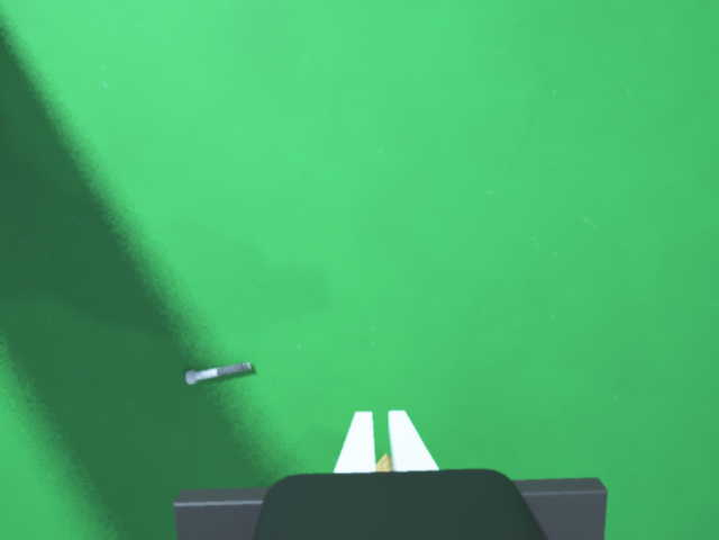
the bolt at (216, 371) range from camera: 25 cm
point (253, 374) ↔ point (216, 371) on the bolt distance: 2 cm
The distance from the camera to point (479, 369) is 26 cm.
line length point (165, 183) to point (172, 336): 7 cm
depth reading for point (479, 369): 26 cm
